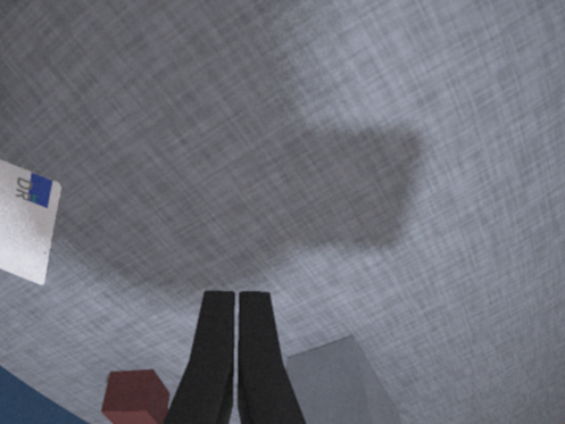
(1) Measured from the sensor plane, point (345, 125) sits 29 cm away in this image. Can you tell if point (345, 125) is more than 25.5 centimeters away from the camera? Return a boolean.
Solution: True
